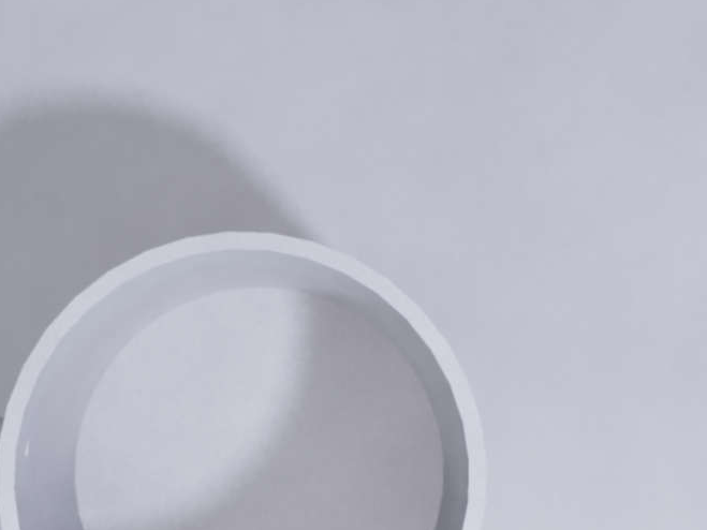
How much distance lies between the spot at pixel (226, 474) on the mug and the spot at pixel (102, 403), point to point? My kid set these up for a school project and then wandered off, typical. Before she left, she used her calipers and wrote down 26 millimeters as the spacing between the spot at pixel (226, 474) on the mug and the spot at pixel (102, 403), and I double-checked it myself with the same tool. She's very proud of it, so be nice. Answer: 26 millimeters
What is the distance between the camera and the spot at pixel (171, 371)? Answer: 323 millimeters
